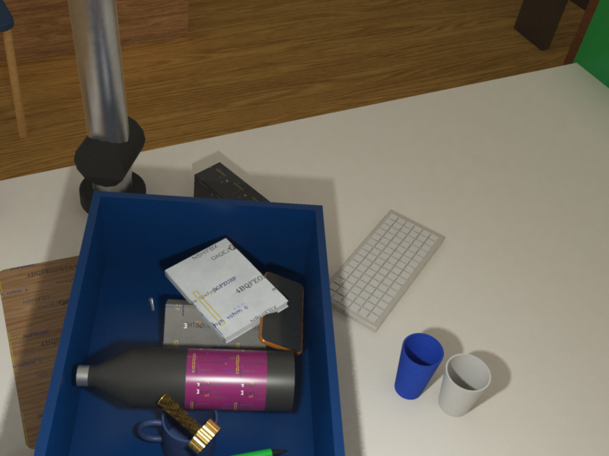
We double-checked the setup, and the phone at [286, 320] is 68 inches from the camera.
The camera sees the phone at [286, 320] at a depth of 68 inches.
